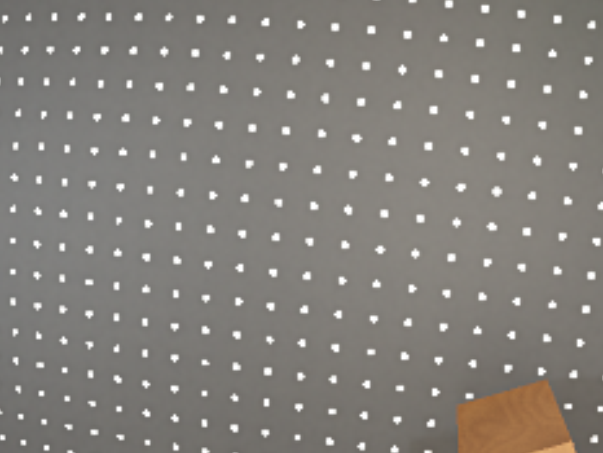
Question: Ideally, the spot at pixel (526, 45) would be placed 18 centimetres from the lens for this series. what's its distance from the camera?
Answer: 16.9 centimetres.

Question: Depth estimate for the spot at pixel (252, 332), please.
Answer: 19.4 centimetres.

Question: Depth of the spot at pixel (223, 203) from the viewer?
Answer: 19.1 centimetres.

